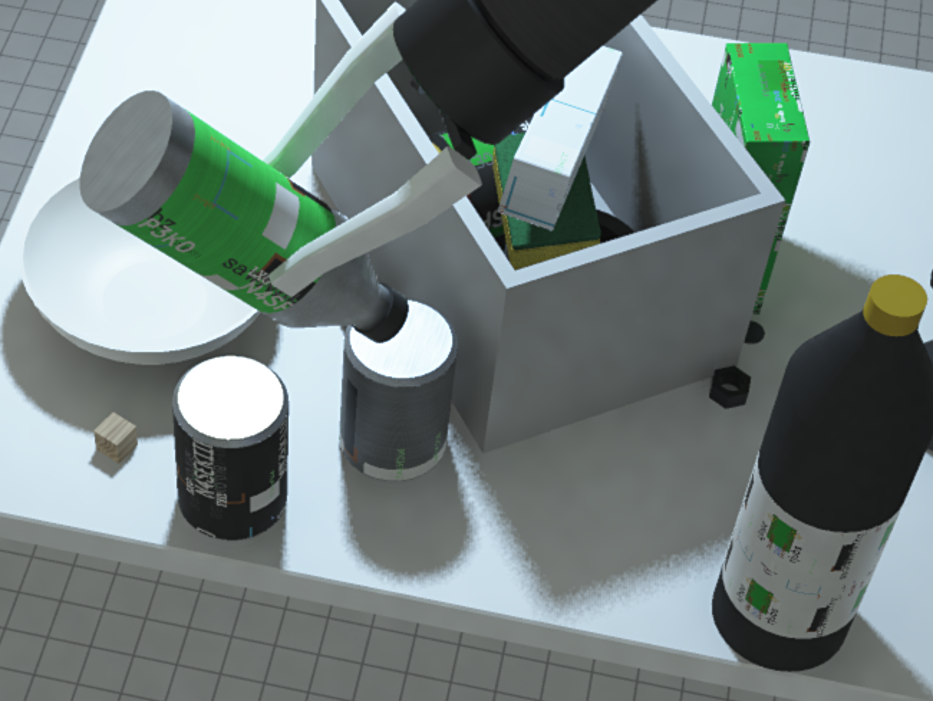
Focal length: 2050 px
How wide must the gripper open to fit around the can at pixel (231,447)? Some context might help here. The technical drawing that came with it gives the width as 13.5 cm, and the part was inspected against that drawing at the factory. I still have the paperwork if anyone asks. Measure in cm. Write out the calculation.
Real size = 13.5 cm (from the question)
So the width is 13.5 cm.
